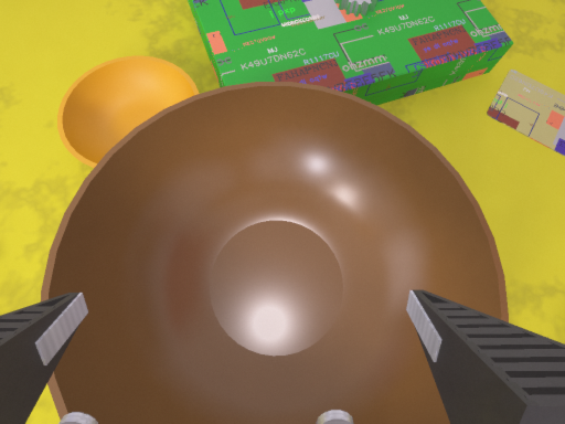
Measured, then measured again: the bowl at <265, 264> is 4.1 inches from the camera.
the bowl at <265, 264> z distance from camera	4.1 inches
